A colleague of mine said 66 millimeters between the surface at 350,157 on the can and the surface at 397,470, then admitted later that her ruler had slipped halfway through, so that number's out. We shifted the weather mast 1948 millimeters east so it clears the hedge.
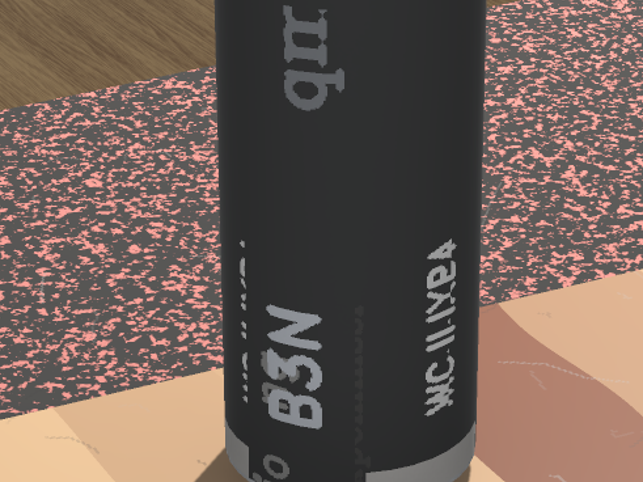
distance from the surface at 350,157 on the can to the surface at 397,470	71 millimeters
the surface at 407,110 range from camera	477 millimeters
